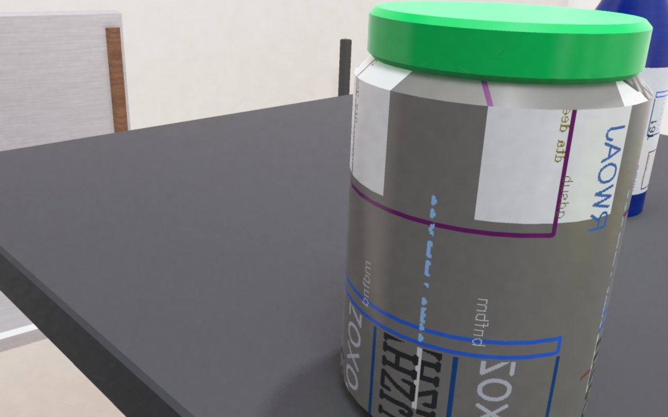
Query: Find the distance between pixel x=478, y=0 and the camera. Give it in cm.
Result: 358.6 cm
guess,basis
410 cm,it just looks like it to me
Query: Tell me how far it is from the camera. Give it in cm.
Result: 358.6 cm
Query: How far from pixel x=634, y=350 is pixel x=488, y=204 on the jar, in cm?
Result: 14 cm
